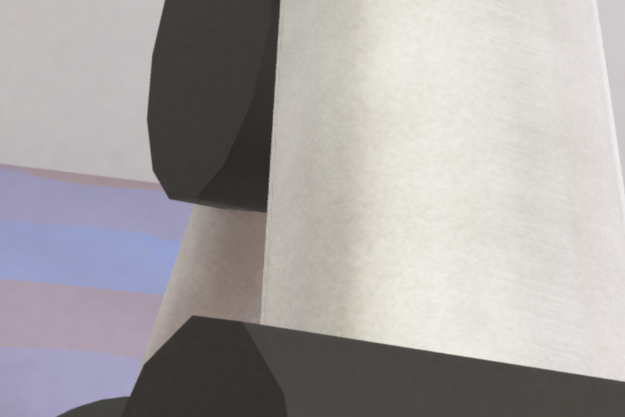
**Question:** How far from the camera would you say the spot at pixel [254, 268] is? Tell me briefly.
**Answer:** 49.7 cm.

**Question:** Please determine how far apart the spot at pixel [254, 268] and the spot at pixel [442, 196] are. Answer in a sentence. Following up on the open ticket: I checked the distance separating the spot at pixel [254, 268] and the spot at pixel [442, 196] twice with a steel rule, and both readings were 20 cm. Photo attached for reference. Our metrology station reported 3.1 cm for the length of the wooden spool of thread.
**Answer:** I get 20 cm.

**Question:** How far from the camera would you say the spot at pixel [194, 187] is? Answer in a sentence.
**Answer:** The depth is 47.2 cm.

